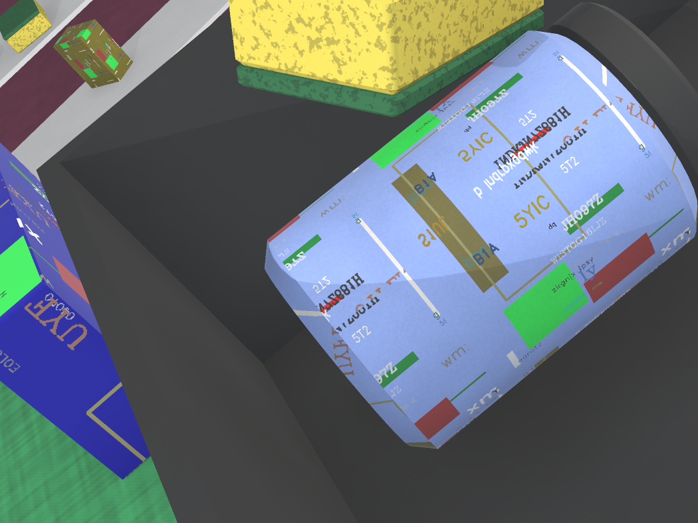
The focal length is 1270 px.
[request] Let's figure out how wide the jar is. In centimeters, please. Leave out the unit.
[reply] 7.8
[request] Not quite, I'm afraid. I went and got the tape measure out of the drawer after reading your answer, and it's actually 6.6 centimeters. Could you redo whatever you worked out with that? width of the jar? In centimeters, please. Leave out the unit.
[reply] 6.6
